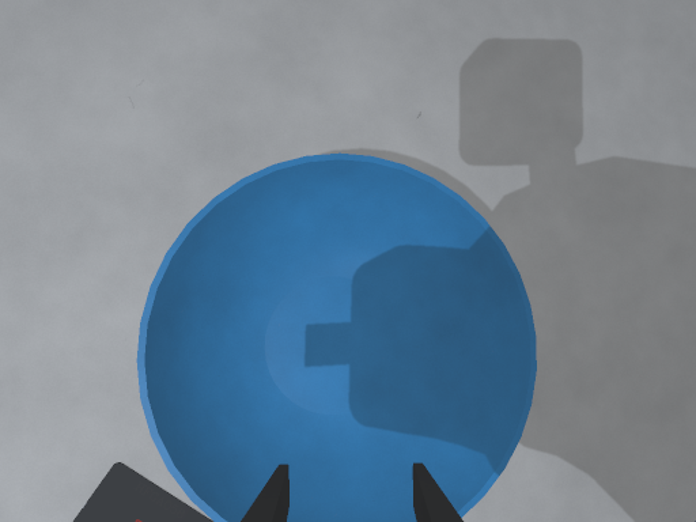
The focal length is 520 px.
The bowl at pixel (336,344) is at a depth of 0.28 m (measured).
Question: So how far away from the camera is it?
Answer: 0.28 m

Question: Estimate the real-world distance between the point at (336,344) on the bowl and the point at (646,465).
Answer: about 0.199 m

